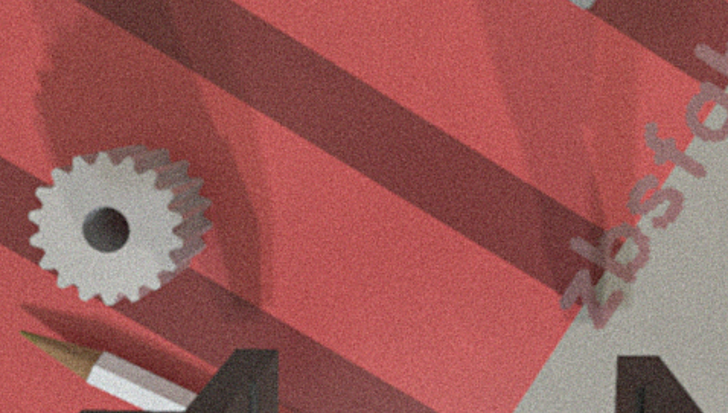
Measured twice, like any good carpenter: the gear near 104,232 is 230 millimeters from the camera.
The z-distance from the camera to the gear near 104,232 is 230 millimeters.
